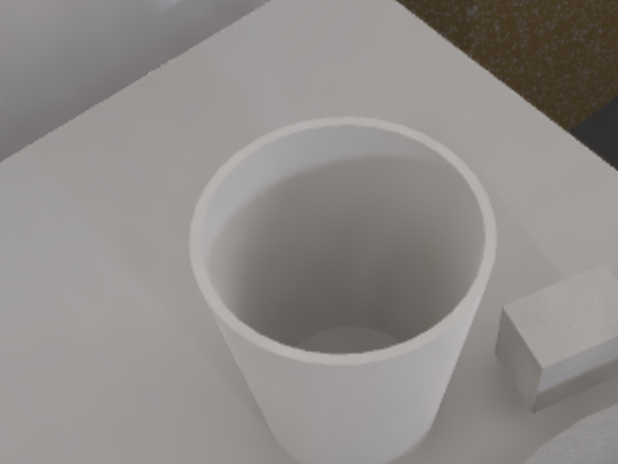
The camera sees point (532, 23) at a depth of 139 cm.
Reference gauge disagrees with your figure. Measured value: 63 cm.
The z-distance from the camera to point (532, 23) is 63 cm.
